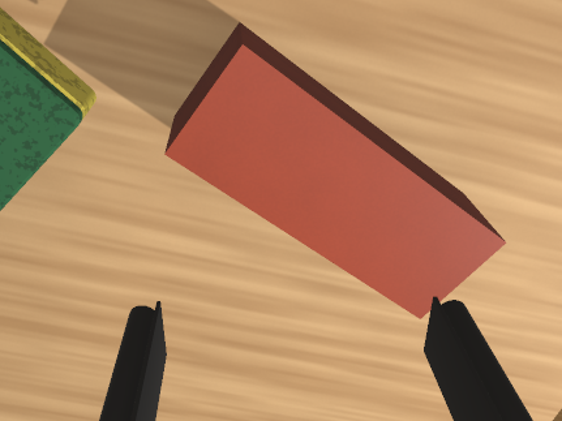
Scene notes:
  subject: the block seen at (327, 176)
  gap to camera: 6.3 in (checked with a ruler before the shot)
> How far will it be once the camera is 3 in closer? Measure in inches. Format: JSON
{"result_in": 3.3}
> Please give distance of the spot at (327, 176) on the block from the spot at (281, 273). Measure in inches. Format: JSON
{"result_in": 2.7}
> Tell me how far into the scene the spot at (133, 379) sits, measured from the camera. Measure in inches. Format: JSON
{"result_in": 3.7}
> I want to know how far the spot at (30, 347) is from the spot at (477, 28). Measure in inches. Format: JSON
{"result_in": 8.2}
